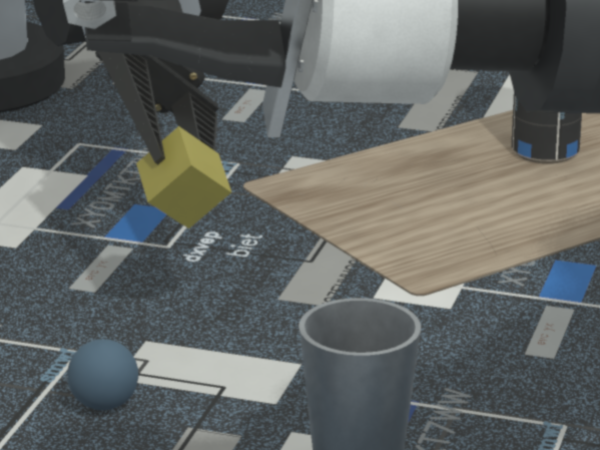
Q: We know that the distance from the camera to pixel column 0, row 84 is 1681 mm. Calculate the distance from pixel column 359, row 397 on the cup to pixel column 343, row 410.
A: About 13 mm.
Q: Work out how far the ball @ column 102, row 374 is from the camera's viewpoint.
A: About 1241 mm.
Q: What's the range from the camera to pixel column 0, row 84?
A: 1681 mm.
